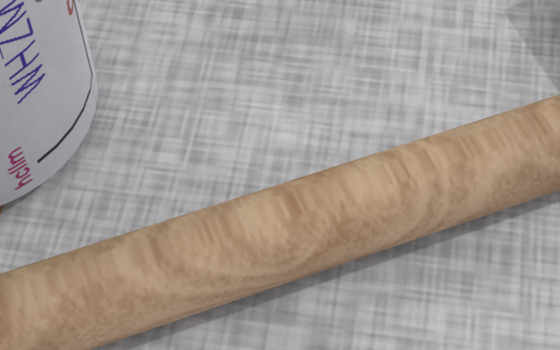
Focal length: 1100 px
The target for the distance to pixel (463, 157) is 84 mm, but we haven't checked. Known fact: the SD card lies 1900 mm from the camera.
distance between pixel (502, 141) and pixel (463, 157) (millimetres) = 12
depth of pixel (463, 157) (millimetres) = 284
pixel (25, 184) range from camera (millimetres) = 302
